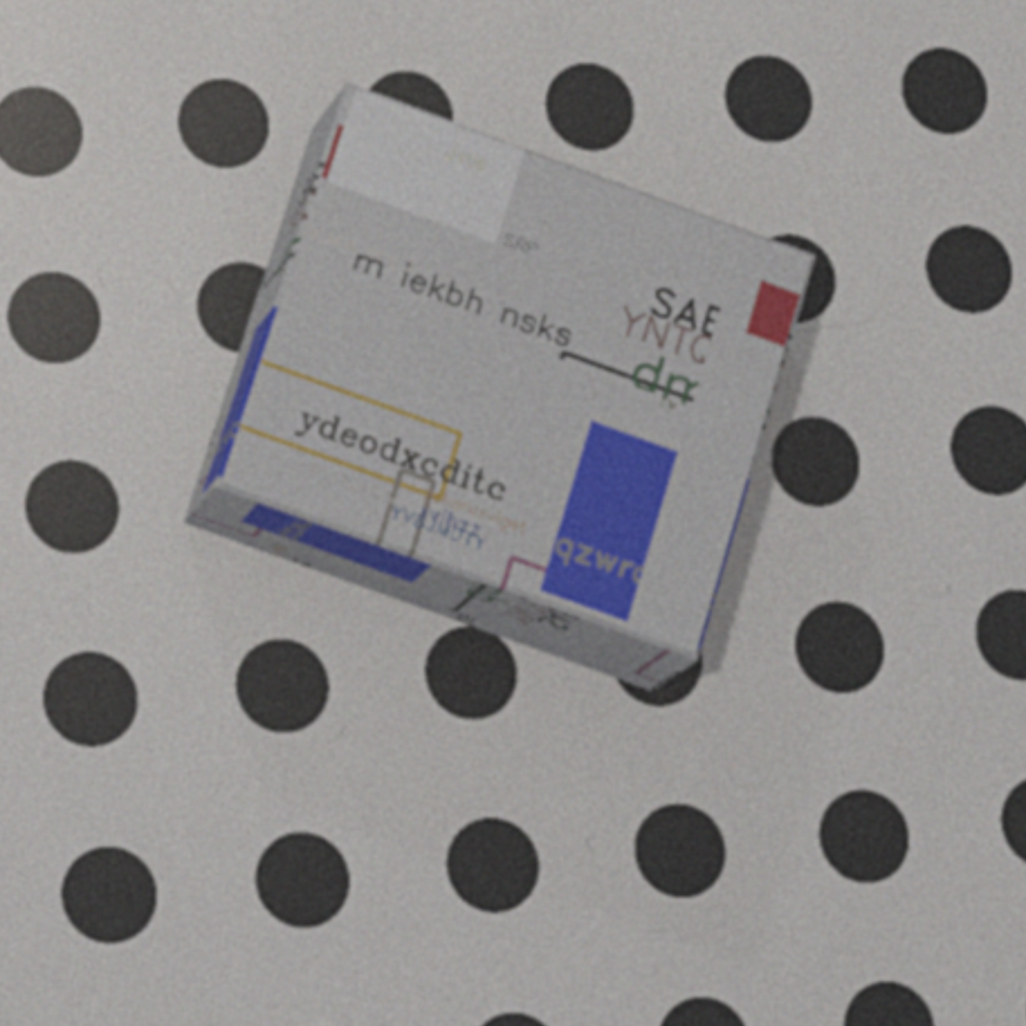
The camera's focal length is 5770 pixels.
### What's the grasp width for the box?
~8.5 cm

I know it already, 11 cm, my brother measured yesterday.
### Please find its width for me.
11 cm

